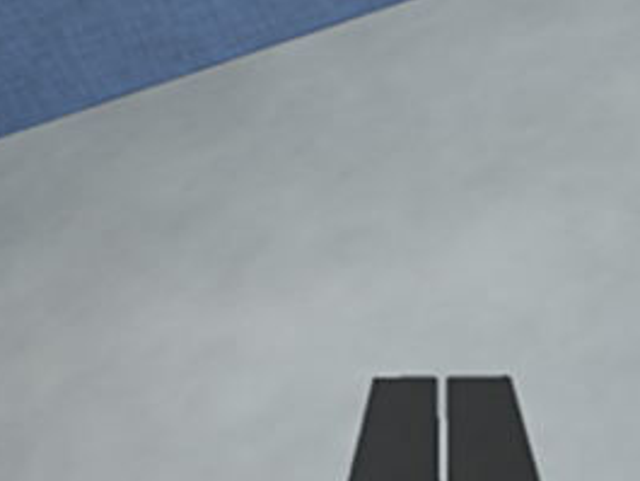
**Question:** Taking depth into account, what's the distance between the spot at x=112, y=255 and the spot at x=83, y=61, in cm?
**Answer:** 21 cm.

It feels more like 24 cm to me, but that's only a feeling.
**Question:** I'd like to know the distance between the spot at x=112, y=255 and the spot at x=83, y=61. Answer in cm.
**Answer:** 21 cm.

